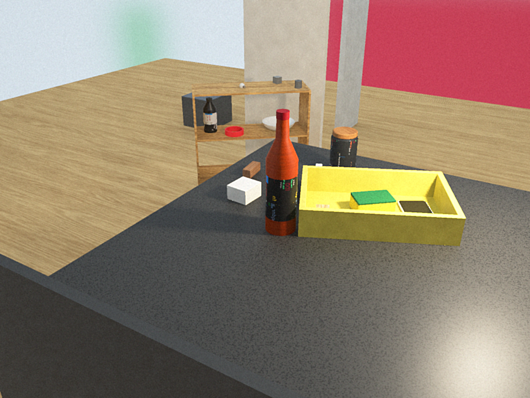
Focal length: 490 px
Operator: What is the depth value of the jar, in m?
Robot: 1.439 meters
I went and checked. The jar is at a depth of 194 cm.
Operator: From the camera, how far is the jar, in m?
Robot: 1.94 meters
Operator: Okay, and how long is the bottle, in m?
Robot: 0.413 meters
